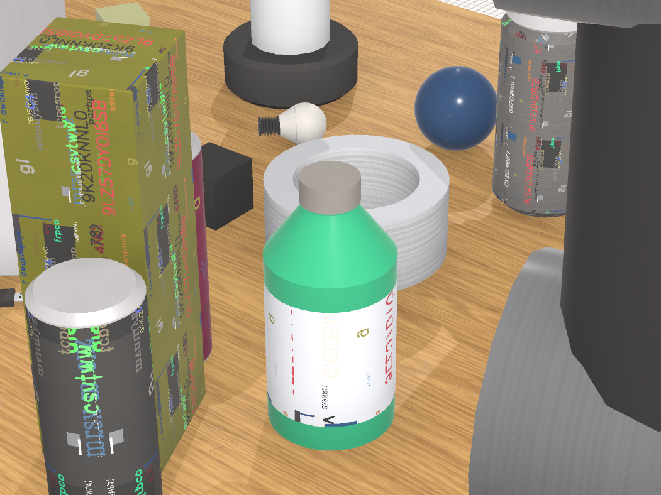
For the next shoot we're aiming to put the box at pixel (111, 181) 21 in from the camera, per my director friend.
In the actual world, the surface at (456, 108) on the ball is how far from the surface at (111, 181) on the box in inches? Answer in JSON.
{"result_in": 15.2}
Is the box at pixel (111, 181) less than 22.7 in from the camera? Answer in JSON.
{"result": false}
